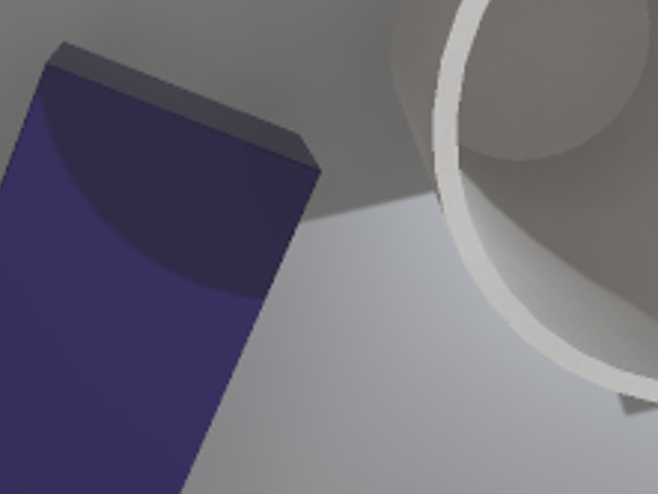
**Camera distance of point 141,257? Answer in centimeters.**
approximately 21 centimetres

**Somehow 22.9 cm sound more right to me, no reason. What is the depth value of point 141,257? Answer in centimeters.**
approximately 21 centimetres

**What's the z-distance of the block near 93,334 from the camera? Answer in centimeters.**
approximately 21.3 centimetres

